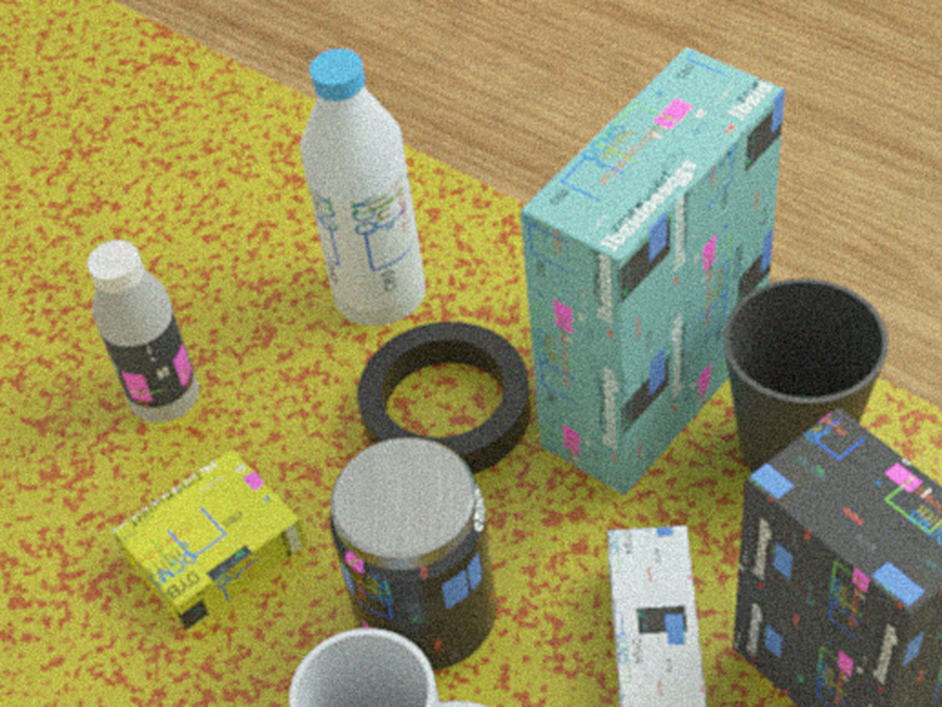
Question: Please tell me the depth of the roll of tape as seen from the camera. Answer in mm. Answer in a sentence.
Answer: The range from the camera to the roll of tape is 1070 mm.

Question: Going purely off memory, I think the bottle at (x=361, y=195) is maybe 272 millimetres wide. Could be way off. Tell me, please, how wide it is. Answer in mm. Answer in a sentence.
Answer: The bottle at (x=361, y=195) measures 60 mm across.

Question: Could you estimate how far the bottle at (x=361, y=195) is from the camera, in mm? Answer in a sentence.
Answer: The bottle at (x=361, y=195) has a depth from the camera of 1012 mm.

